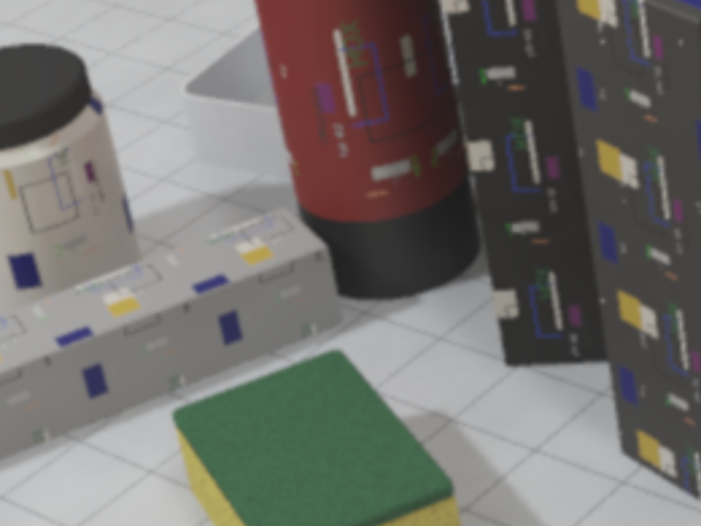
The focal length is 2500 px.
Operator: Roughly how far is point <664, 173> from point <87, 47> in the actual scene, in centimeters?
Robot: 56.6
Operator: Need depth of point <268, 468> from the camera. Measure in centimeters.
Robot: 90.9
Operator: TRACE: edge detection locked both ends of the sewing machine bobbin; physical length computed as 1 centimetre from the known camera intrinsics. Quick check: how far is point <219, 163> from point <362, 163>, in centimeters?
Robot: 17.7
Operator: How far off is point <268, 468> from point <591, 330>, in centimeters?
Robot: 15.7
